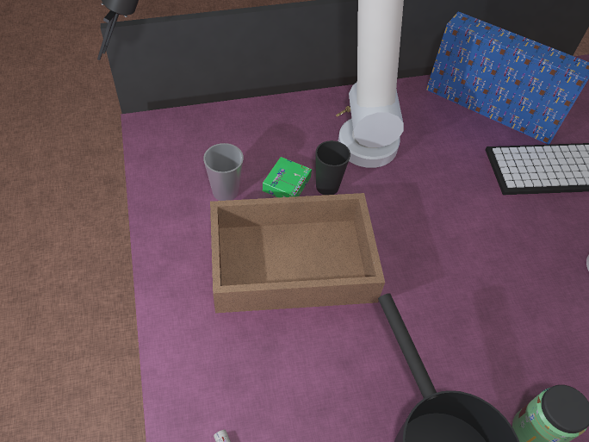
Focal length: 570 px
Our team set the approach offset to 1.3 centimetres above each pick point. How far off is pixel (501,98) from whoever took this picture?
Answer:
132.2 centimetres
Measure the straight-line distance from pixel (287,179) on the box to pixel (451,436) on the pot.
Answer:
57 centimetres
